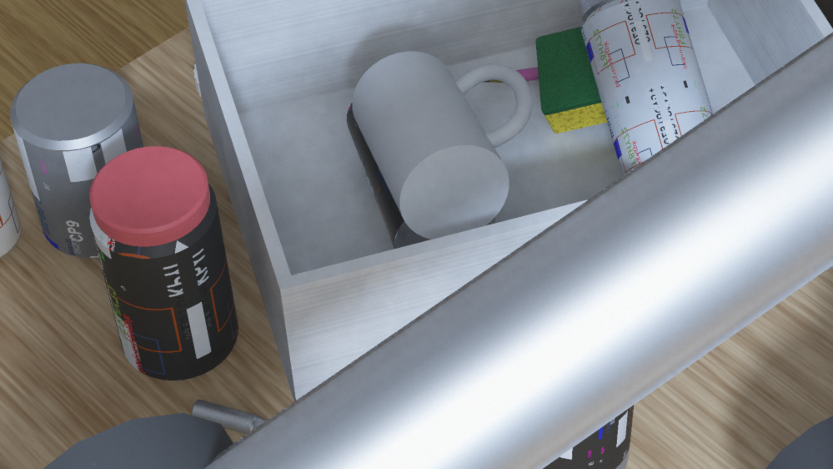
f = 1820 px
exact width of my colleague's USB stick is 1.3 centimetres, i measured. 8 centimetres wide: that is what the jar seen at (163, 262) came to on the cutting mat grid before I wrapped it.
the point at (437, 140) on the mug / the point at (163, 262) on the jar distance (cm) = 19
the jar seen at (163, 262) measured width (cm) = 8
